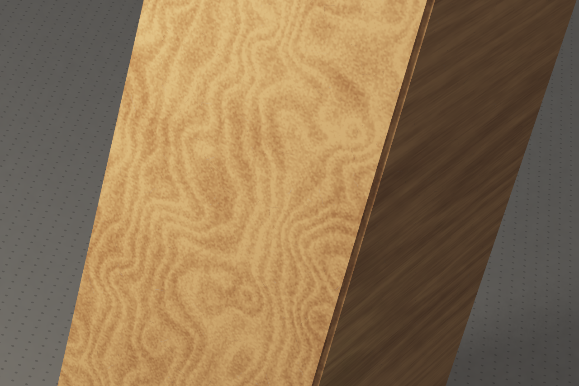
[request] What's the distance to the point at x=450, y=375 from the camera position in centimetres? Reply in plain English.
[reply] It's 187 cm away.
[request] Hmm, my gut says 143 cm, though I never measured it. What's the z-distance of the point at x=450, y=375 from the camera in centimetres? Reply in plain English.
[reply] 187 cm, roughly.
